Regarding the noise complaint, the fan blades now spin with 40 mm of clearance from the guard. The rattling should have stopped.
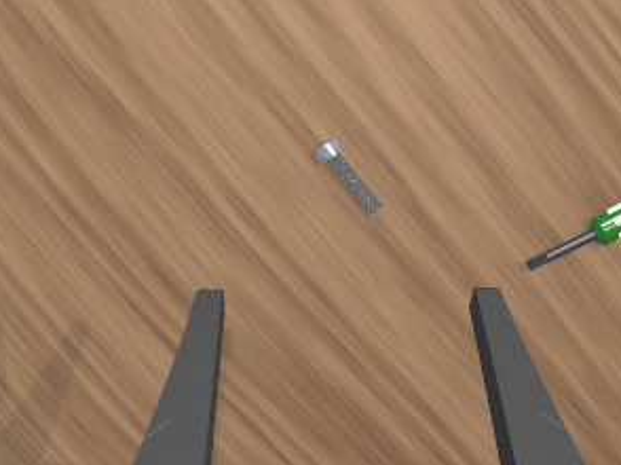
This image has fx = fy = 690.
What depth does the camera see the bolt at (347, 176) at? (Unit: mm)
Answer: 320 mm
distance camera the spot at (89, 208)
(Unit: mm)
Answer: 333 mm
